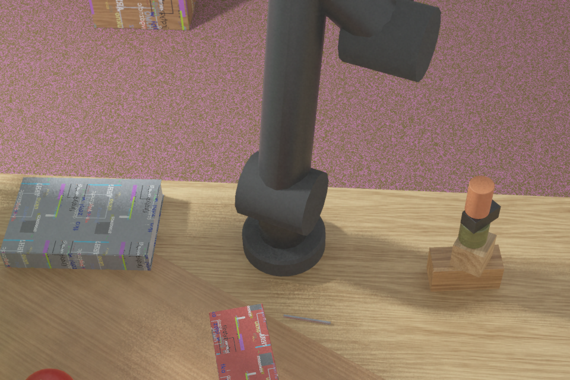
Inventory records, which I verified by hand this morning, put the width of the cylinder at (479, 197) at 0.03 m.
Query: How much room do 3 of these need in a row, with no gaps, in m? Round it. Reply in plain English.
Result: That comes to 0.09 m.
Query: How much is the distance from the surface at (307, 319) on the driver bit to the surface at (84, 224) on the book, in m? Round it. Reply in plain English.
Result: It comes to 0.35 m.
